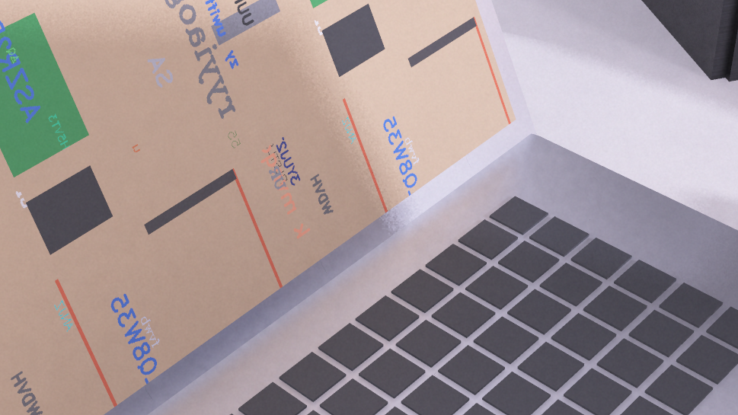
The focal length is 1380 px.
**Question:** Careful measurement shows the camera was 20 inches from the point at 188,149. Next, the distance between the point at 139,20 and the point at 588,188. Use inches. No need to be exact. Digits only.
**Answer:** 8

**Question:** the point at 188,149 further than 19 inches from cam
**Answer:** yes

